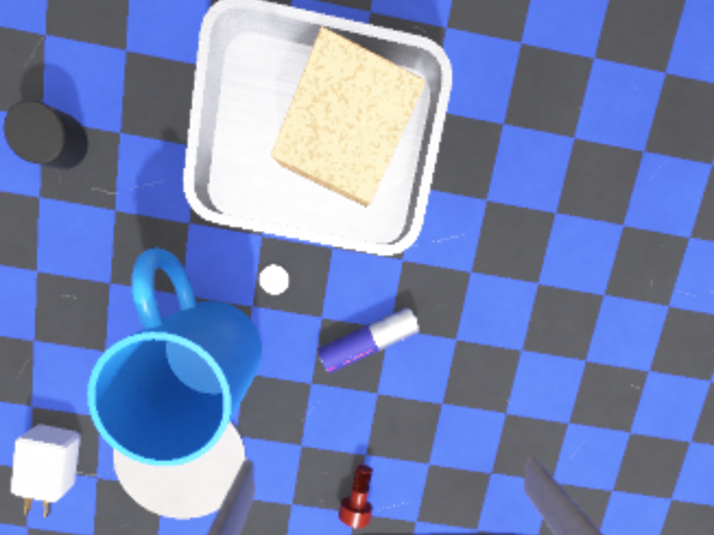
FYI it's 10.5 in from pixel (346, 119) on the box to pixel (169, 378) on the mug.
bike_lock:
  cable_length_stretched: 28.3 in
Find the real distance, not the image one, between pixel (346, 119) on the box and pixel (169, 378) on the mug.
Straight line: 10.5 in.

